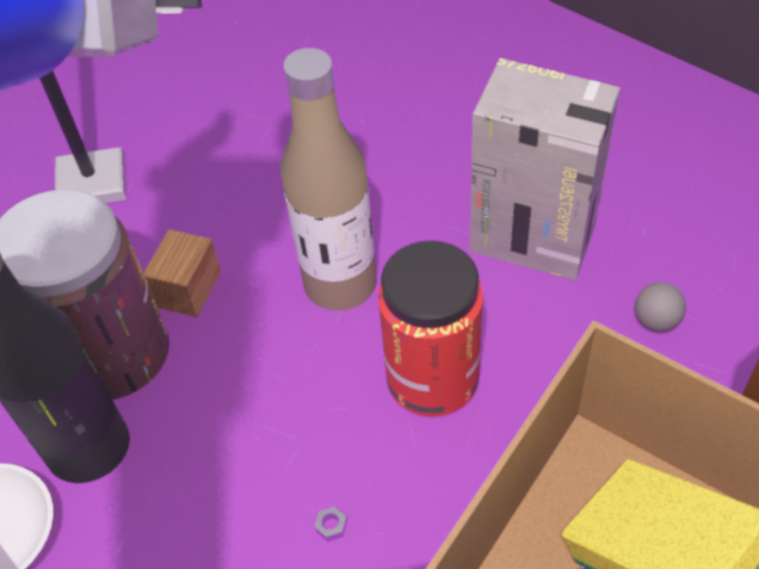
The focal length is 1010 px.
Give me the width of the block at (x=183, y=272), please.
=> The width across the block at (x=183, y=272) works out to 52mm.
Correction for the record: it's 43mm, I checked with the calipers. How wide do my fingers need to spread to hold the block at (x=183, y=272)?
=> Measured across, the block at (x=183, y=272) comes to 43mm.
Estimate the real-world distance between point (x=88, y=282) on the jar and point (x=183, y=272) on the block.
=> Measured in 3D, the distance from point (x=88, y=282) on the jar to point (x=183, y=272) on the block is 101mm.
